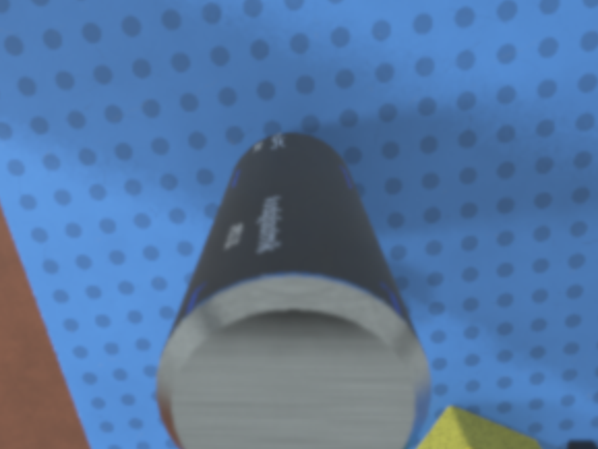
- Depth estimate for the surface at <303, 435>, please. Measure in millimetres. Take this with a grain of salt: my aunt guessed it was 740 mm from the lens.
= 95
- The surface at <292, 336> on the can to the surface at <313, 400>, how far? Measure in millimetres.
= 14
